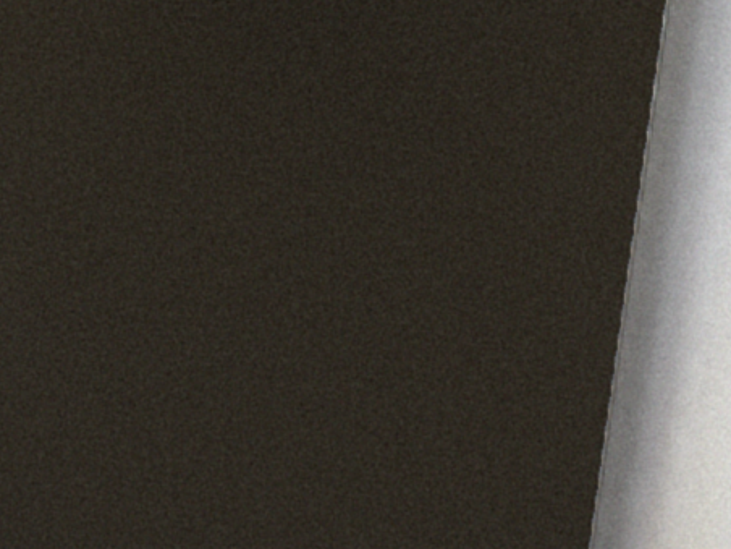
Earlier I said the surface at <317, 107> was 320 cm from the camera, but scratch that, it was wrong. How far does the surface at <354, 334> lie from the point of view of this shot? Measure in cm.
Roughly 330 cm.
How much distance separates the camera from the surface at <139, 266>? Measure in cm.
Somewhere near 337.6 cm.
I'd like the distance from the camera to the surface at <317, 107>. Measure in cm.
Its depth is about 360.9 cm.
